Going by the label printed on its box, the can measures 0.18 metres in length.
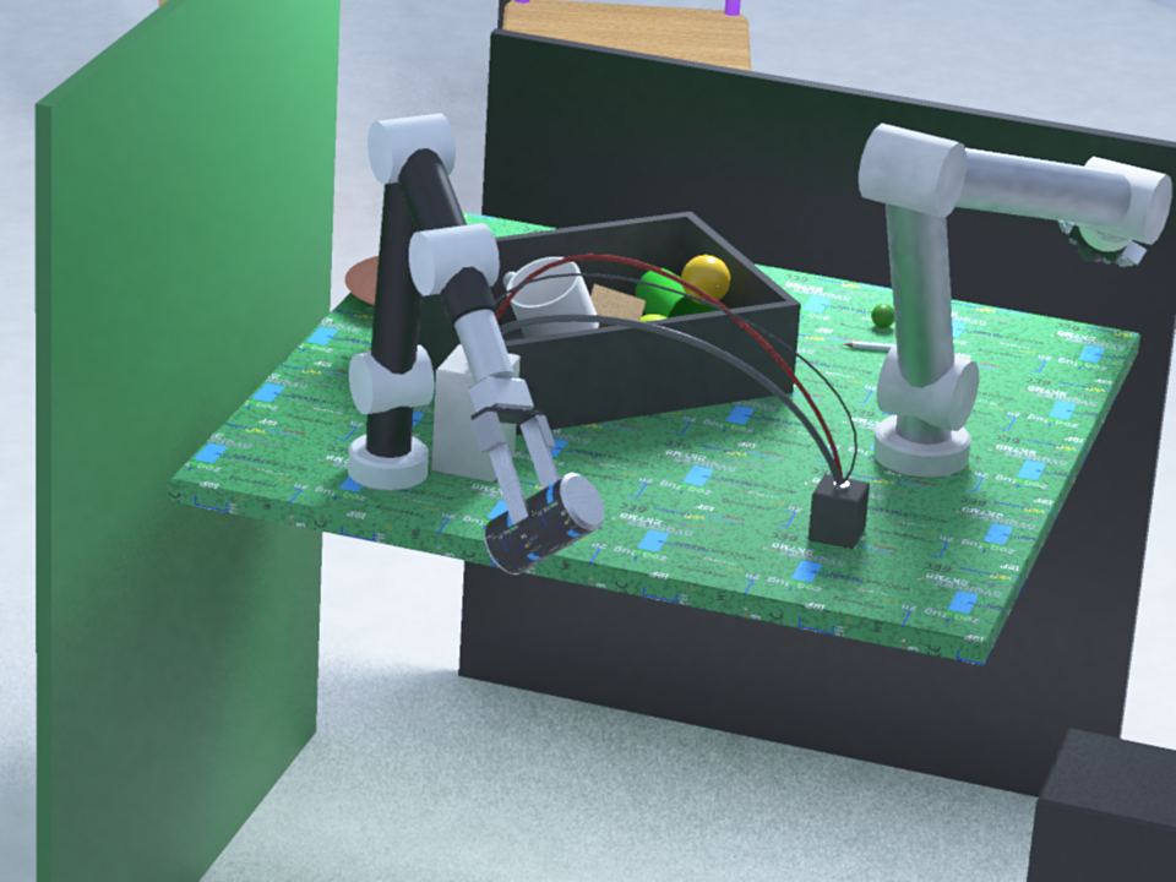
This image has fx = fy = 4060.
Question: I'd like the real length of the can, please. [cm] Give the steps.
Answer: Real size ≈ 18.0 cm, as given
No estimate is needed, so the answer is 18.0 cm.
